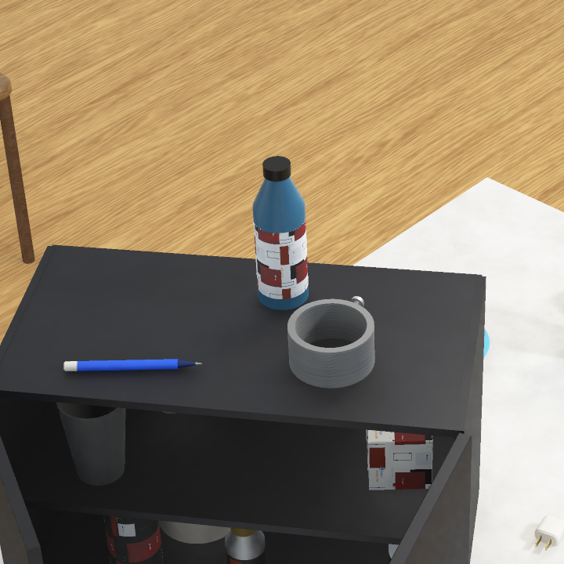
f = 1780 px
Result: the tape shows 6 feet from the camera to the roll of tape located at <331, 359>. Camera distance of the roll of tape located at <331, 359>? 6 feet
